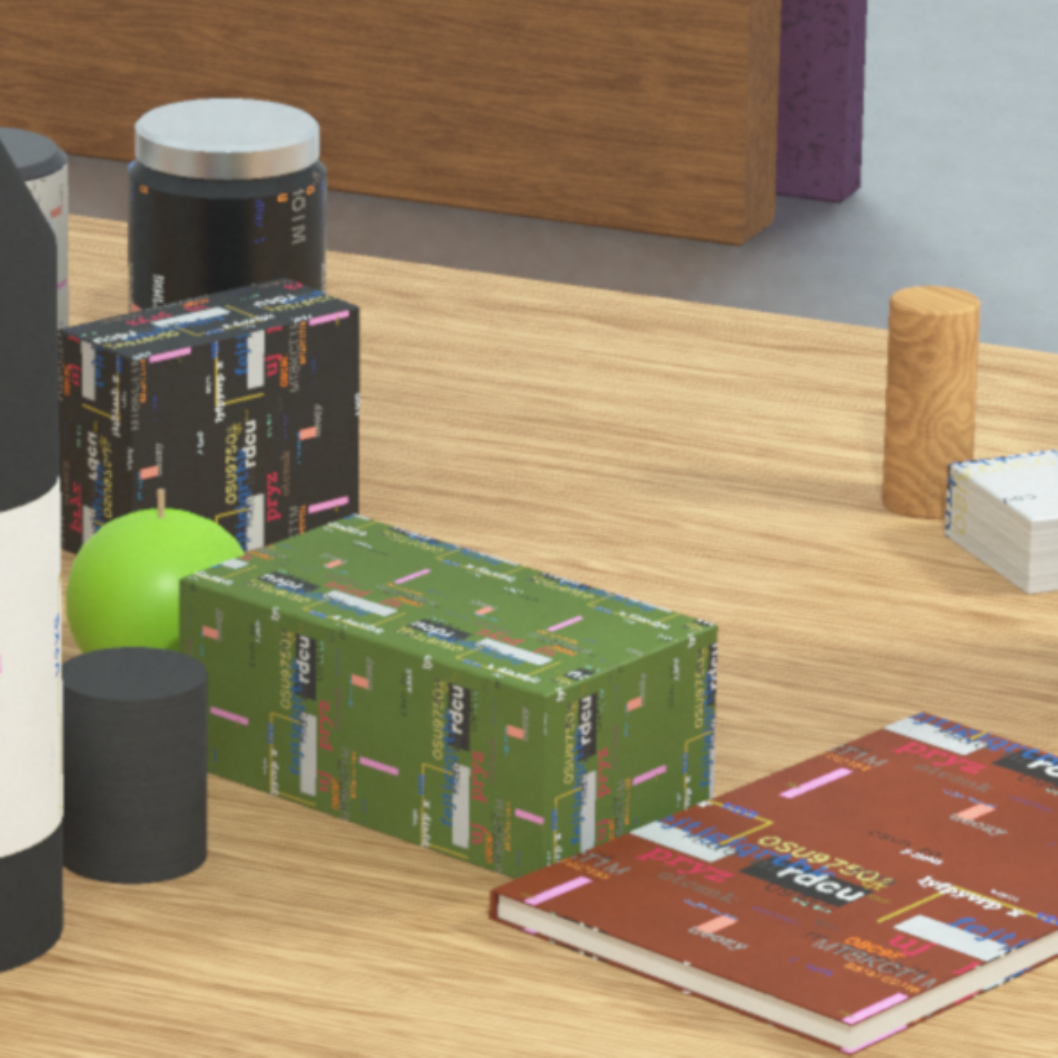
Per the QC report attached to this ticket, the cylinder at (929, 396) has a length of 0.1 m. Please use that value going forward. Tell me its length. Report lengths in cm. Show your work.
Actual size ≈ 10.0 cm, as given
There's nothing to calculate: the length is 10.0 cm.
